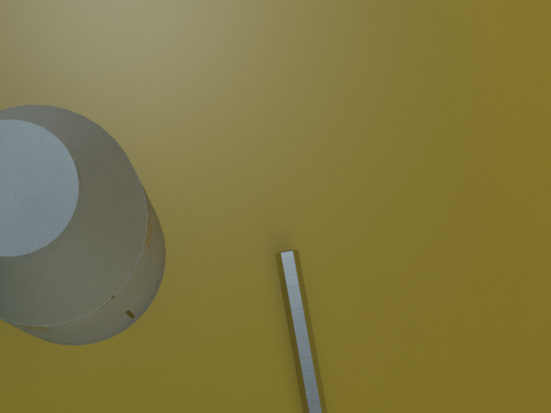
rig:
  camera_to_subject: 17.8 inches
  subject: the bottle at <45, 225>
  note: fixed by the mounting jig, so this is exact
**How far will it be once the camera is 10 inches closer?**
It works out to 7.8 inches.

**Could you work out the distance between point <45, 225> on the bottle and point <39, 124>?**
I get 1.6 inches.

